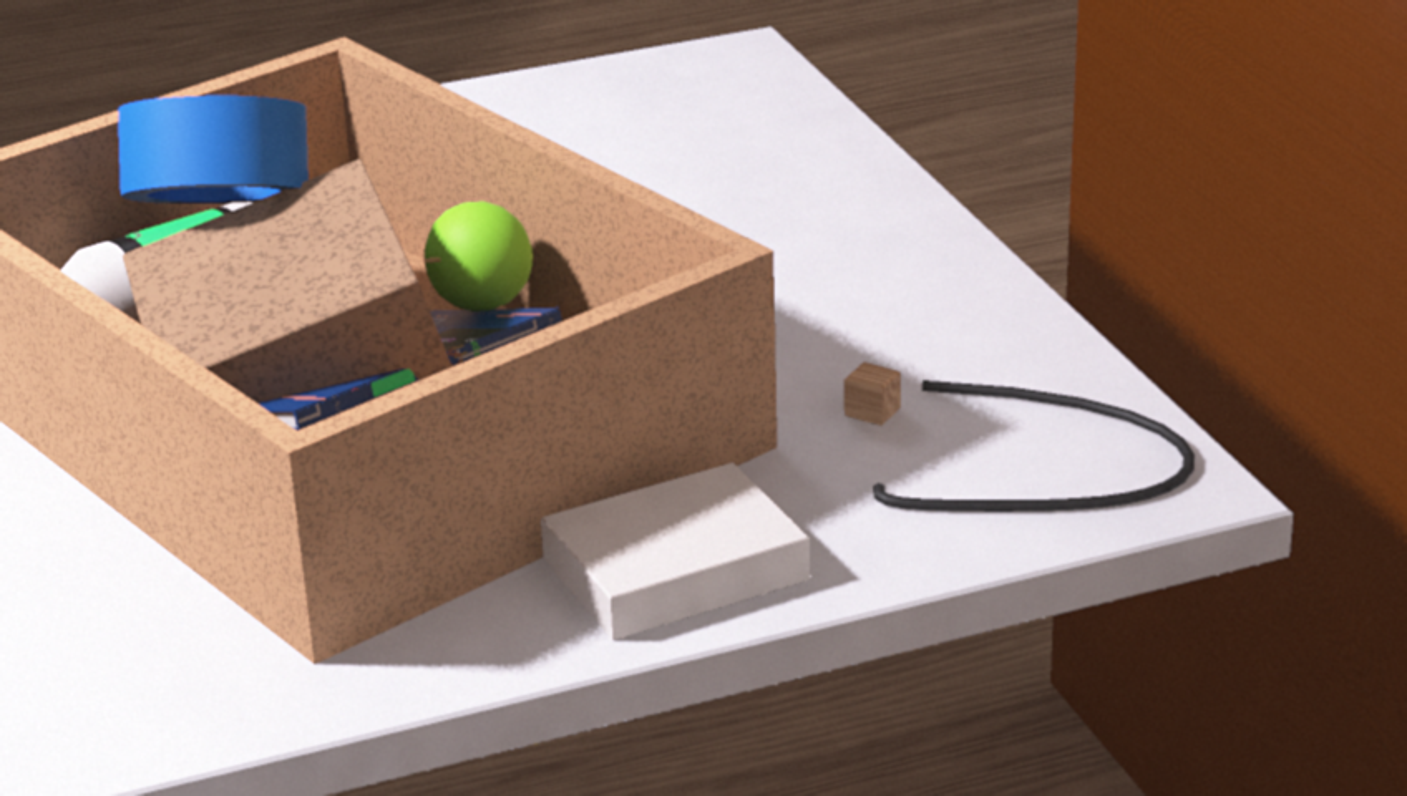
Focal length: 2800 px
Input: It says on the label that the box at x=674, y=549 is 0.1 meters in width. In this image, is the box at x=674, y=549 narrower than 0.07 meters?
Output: no
